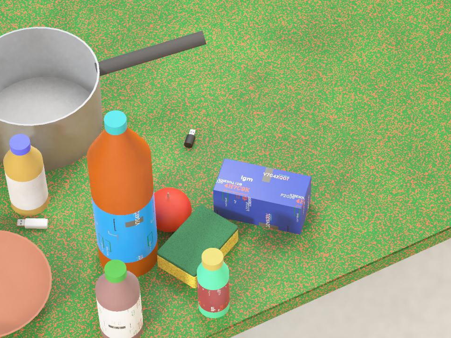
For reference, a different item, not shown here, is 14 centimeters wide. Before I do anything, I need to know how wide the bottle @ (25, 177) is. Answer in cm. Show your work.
Distance from the camera ~ 242.1 cm
Edge pixels: (6, 178), (44, 171)
Span in the image = sqrt((44 - 6)**2 + (178 - 171)**2) = 39 px
Focal length ~ 1650 px
Physical span = distance from the camera * span in the image / focal length = 242.1 * 39 / 1650 = 5.7 cm
